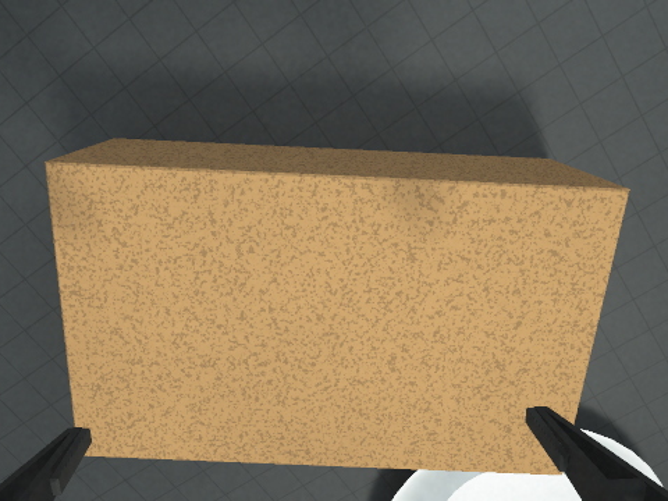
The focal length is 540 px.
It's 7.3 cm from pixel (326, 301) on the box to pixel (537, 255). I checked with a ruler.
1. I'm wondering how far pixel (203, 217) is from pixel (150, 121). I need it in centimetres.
7.7
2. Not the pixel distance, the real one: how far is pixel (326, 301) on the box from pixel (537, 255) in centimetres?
7.3
